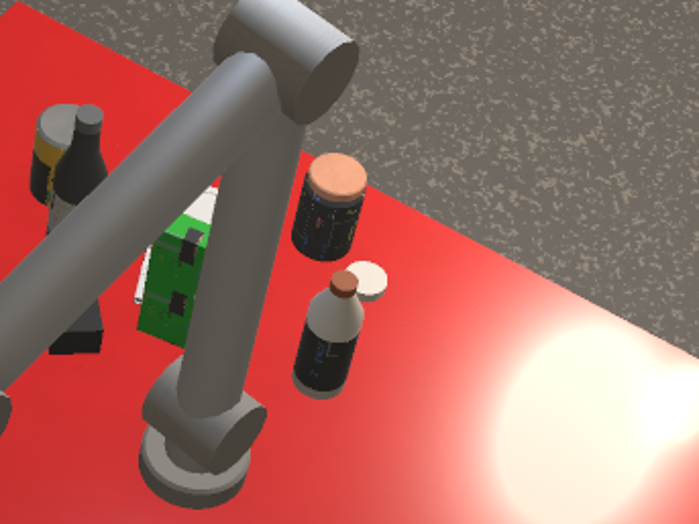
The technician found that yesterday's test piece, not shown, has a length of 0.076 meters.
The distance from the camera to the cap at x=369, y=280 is 3.02 meters.
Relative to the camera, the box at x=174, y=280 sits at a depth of 2.84 meters.
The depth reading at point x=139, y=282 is 2.96 meters.
